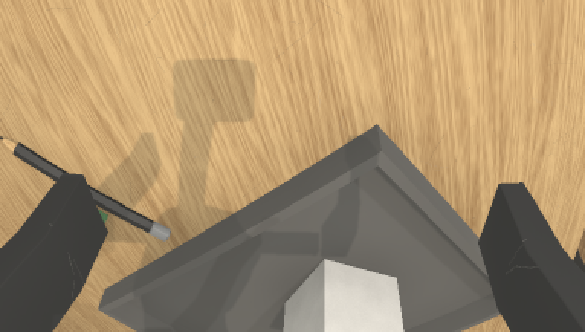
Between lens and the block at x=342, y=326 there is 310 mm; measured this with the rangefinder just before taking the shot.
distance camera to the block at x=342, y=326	310 mm.
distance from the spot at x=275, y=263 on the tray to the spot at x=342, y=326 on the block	83 mm.
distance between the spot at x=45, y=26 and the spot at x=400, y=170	243 mm.
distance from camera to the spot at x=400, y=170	257 mm.
